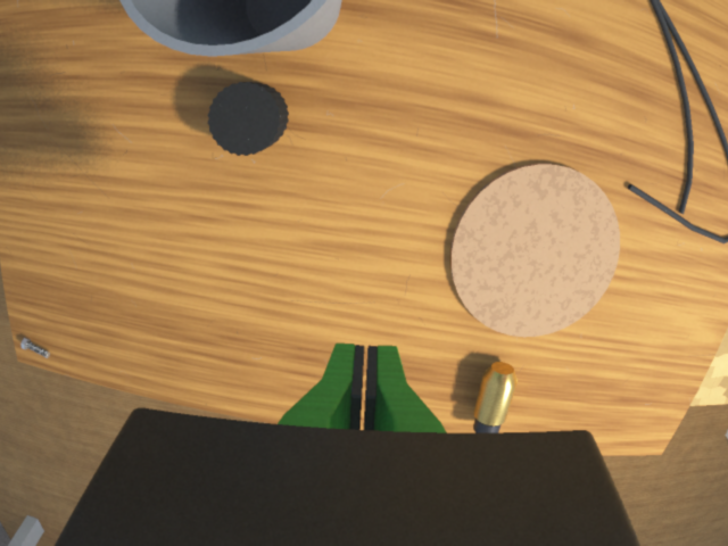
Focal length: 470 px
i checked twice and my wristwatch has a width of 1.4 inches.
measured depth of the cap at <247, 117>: 8 inches
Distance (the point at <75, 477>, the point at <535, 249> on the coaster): 75 inches
